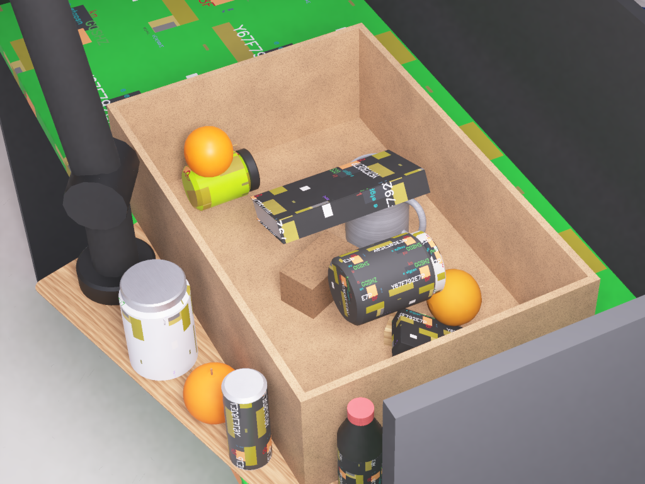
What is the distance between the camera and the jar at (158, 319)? about 1.72 m
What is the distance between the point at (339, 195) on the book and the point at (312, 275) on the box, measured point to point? about 0.14 m
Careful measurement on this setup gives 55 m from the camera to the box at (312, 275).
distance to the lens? It looks closer to 1.85 m, so I'd double-check that 55 m.
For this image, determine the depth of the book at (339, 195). about 1.76 m
